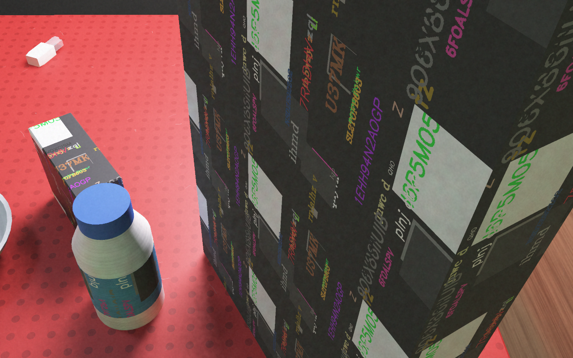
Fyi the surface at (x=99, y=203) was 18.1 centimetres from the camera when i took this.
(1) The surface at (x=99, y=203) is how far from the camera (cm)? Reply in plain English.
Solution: The distance between the lens and the surface at (x=99, y=203) is 18.1 centimetres.
